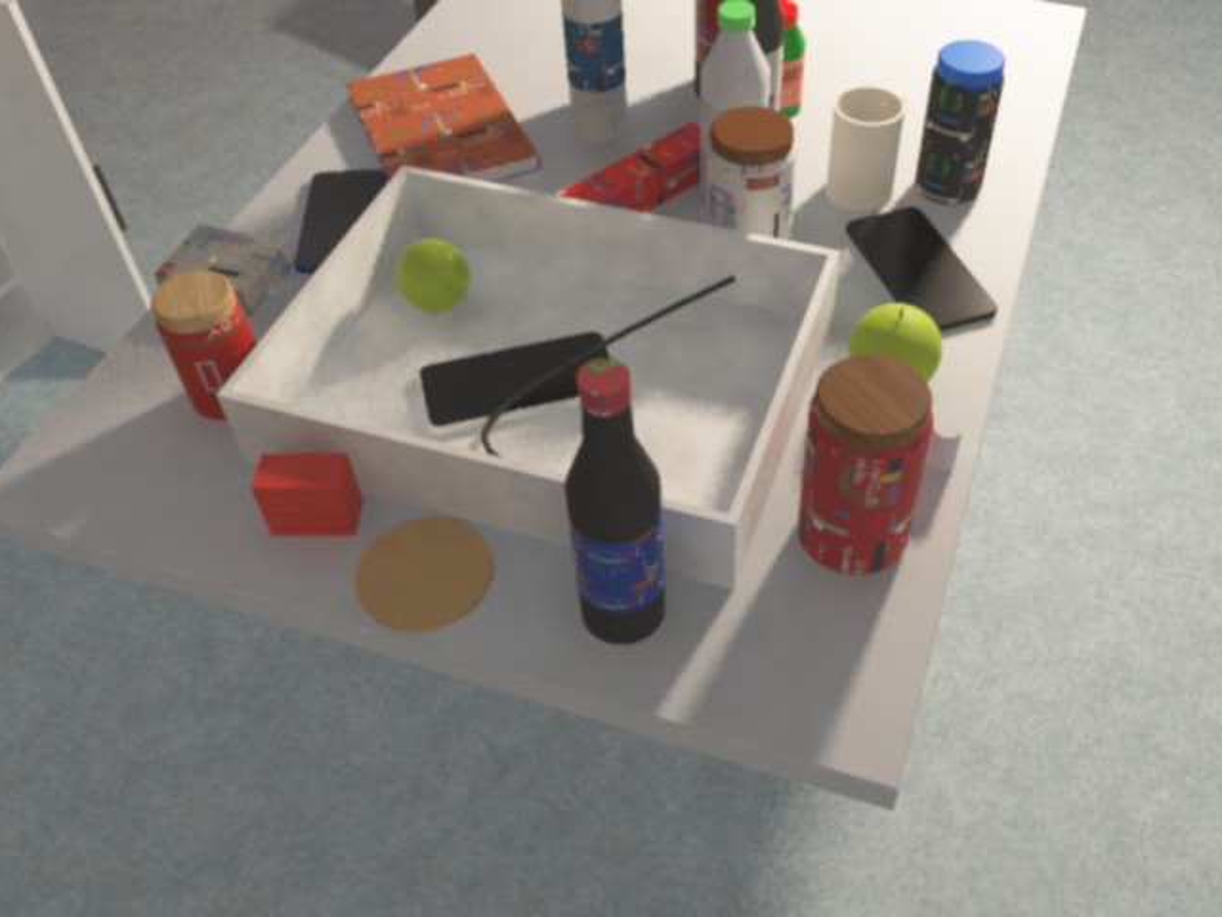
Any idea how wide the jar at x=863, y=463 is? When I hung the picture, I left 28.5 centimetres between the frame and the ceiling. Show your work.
Depth ≈ 79.0 cm
Edges: (805, 459), (923, 470)
Size in the image = √((923 - 805)² + (470 - 459)²) = 119 px
Focal length ≈ 1200 px
Physical size = depth × size in the image / focal length = 79.0 × 119 / 1200 = 7.8 cm
